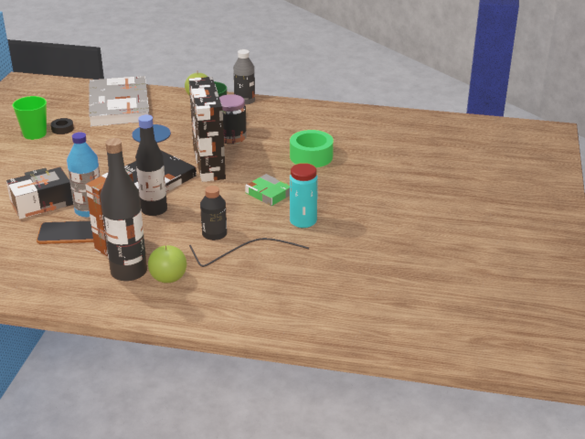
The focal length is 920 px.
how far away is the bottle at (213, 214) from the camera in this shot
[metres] Approx. 1.96 m
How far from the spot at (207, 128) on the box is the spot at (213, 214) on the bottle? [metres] Approx. 0.26 m
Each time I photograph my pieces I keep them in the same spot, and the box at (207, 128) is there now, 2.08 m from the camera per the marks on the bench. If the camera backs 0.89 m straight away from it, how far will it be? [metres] 2.97 m
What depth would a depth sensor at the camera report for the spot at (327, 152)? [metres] Approx. 2.2 m
